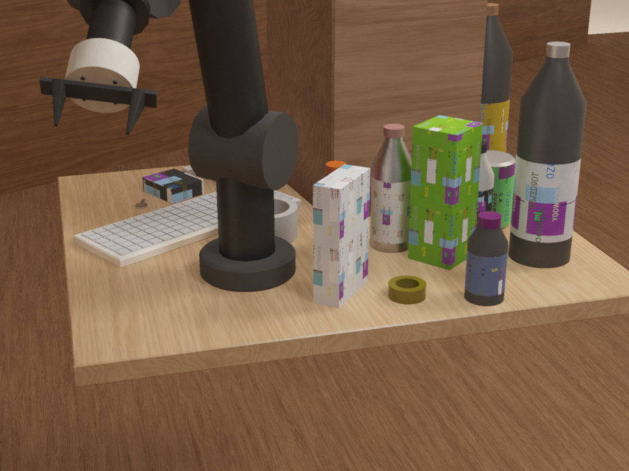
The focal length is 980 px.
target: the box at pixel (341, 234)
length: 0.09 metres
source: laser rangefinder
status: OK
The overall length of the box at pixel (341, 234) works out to 0.09 metres.
